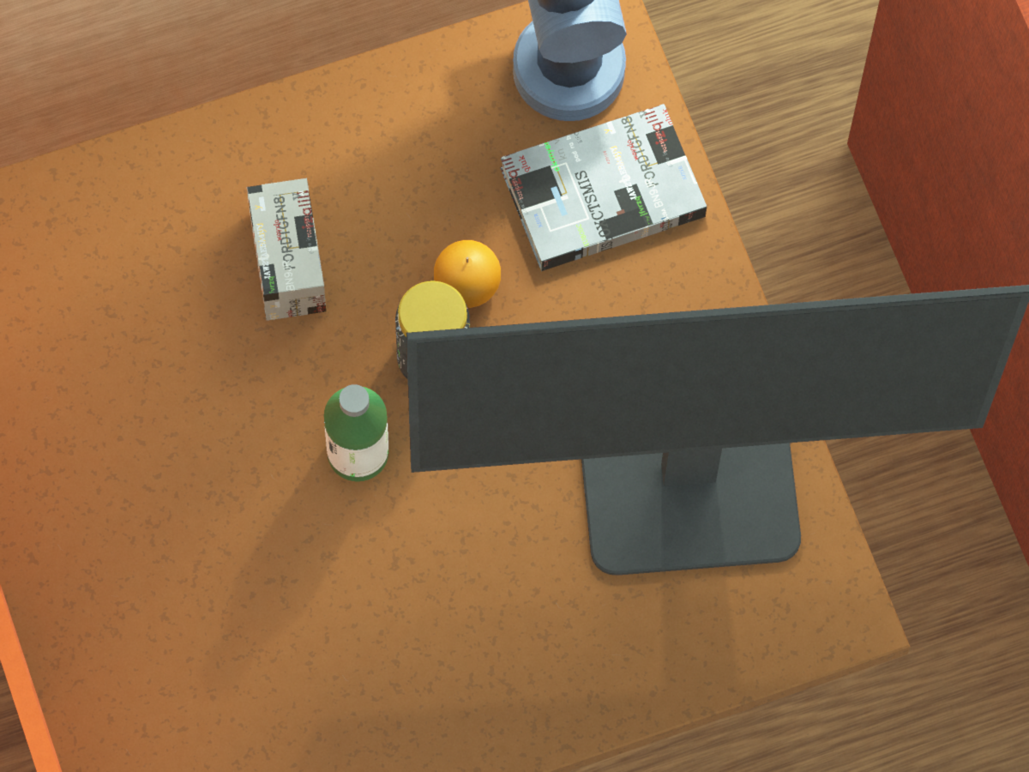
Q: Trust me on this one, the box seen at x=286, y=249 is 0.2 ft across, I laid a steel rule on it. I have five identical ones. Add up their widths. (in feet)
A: 1 ft.
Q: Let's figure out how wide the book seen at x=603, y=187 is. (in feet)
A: About 0.4 ft.
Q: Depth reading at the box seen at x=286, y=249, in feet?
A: About 12.6 ft.
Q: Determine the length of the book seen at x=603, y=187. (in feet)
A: About 0.6 ft.
